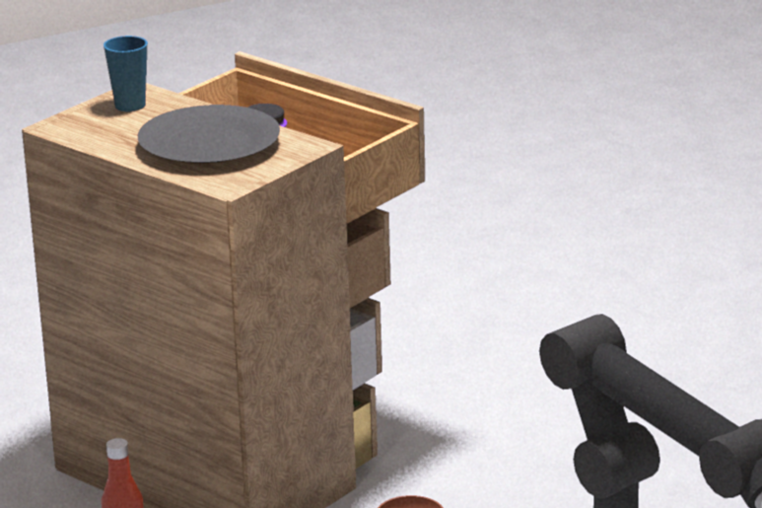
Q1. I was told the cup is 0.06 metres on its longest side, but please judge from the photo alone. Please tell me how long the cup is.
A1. Approx. 0.11 metres.

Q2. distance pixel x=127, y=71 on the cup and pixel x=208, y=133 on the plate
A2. Approx. 0.16 metres.

